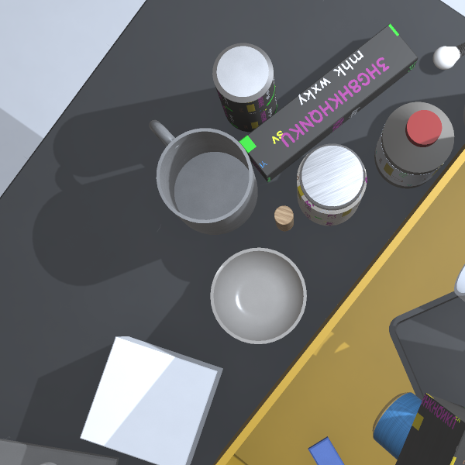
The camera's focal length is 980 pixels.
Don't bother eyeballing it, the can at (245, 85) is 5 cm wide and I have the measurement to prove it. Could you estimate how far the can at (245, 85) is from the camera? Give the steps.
Actual size ≈ 5.0 cm (as stated)
Endpoints: (218, 96), (273, 77)
Size in pixels = sqrt((273 - 218)^2 + (96 - 77)^2) = 58 px
Distance = focal length * actual size / size in pixels = 980 * 5.0 / 58 = 84.5 cm
